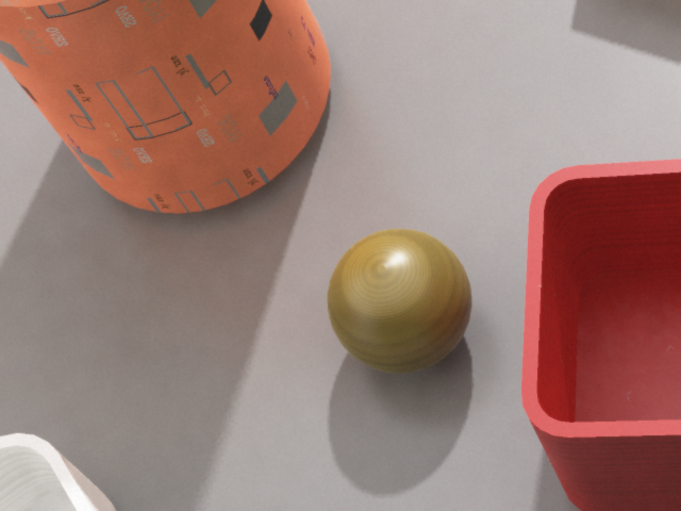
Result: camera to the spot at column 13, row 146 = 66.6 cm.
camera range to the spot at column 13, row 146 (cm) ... 66.6
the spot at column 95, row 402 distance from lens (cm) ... 61.1
